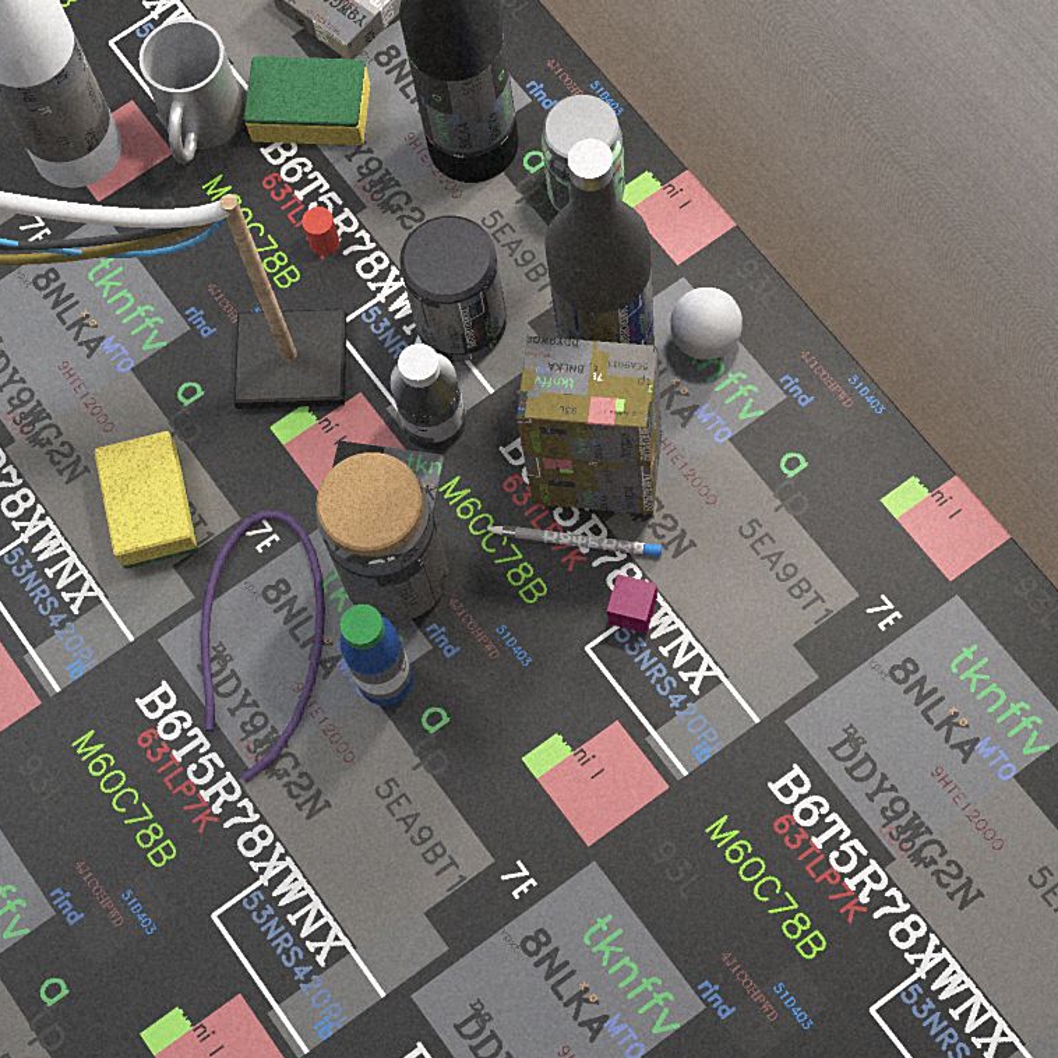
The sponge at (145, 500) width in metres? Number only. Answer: 0.06
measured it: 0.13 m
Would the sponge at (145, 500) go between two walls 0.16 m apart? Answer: Yep
